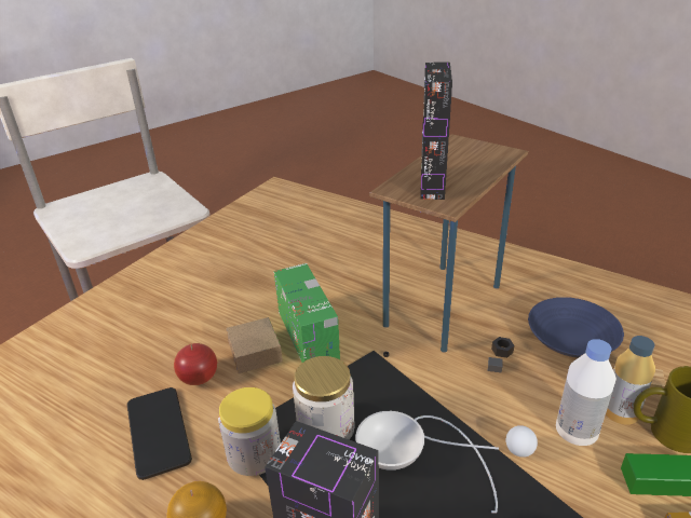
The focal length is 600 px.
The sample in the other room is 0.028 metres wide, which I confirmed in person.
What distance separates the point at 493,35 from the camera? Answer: 3.551 metres
